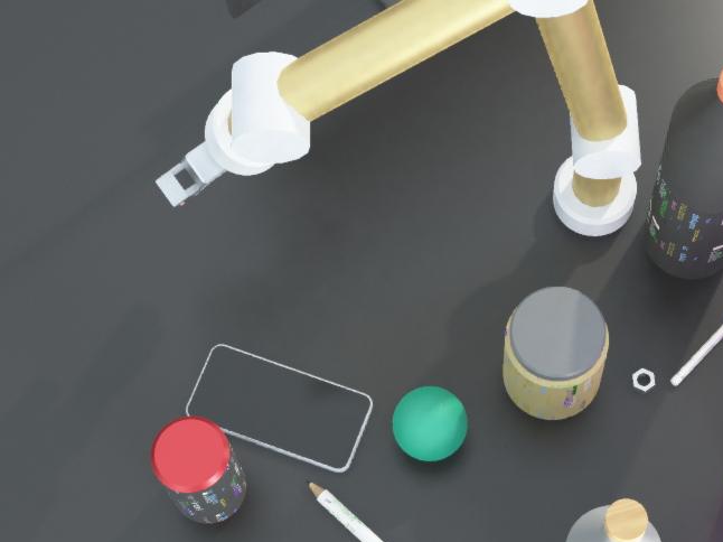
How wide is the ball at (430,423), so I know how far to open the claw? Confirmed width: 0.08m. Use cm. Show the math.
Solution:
Actual span = 8.0 cm (from the question)
No estimate is needed, so the answer is 8.0 cm.
